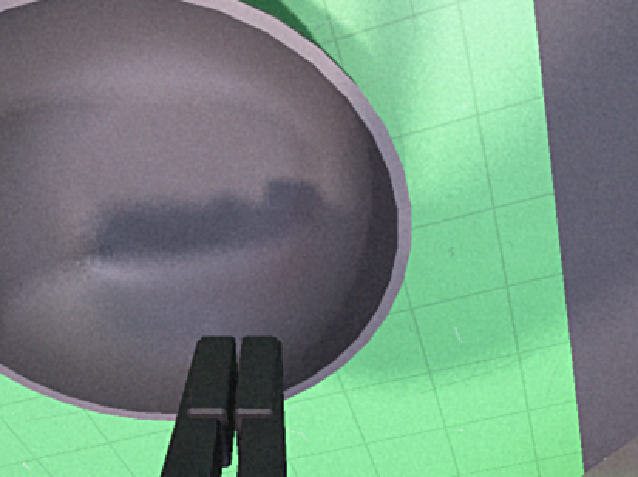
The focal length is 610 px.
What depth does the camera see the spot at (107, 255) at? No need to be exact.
The camera is 17 centimetres from the spot at (107, 255).
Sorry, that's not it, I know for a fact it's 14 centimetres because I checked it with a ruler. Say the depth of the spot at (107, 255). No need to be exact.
14 centimetres, as you mentioned.
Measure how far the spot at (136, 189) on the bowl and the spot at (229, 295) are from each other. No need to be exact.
It comes to 3 centimetres.
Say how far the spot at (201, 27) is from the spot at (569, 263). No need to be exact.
It comes to 10 centimetres.
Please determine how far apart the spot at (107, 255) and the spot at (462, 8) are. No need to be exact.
It comes to 9 centimetres.
